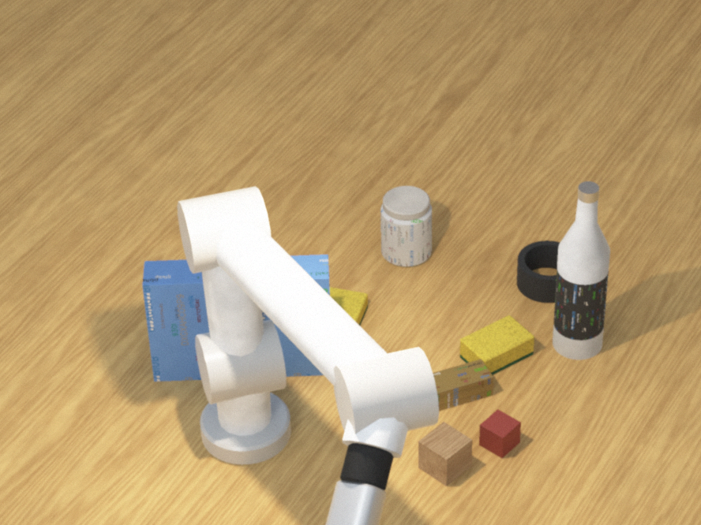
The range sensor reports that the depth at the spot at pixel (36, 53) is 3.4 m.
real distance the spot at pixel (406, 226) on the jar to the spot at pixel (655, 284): 0.4 m.
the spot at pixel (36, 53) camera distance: 3.4 m.
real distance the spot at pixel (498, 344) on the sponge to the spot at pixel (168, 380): 0.5 m.
